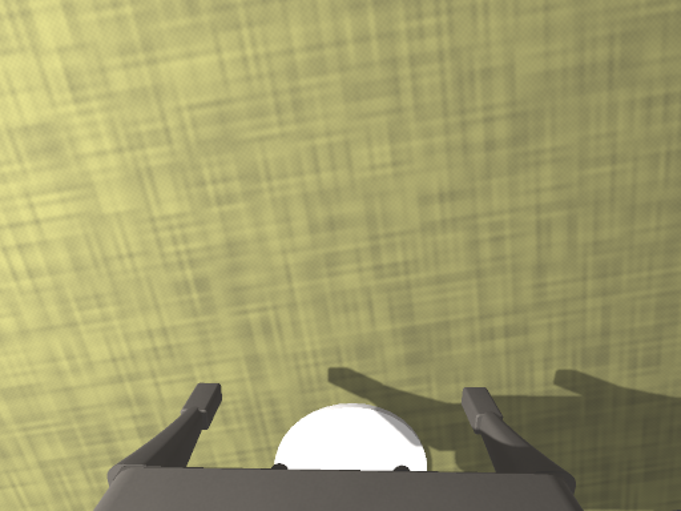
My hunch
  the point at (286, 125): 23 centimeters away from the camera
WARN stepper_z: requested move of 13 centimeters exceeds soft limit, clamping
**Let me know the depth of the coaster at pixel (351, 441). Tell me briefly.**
Roughly 23 centimeters from the viewpoint.

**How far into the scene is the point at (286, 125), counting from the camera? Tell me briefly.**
It's about 18.6 centimeters away.

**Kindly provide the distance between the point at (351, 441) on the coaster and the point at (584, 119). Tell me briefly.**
22.1 centimeters

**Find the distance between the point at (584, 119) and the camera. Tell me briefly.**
The depth is 18.8 centimeters.

